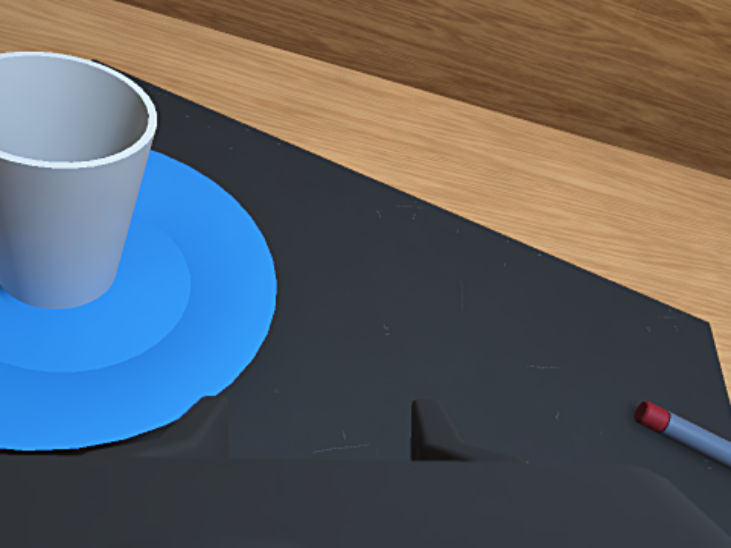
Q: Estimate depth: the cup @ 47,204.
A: ~22 cm
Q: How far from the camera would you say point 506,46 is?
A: ~68.1 cm
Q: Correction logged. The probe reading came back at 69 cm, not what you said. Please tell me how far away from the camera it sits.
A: 69 cm
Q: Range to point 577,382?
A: ~35.7 cm
